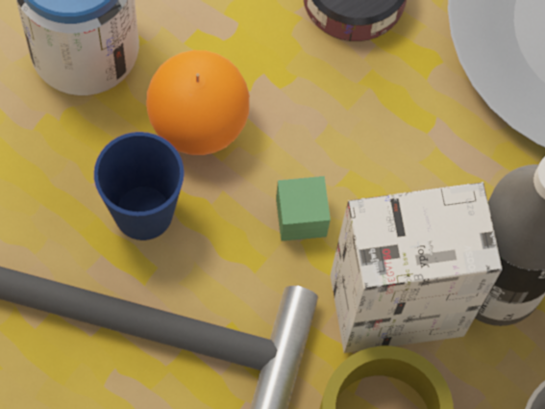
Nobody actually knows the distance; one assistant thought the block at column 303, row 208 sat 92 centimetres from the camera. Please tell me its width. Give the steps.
Depth ≈ 112.2 cm
Edge pixels: (277, 210), (328, 206)
Apparent size = sqrt((328 - 277)^2 + (210 - 206)^2) = 51 px
Focal length ≈ 1480 px
Physical size = depth * apparent size / focal length = 112.2 * 51 / 1480 = 3.9 cm
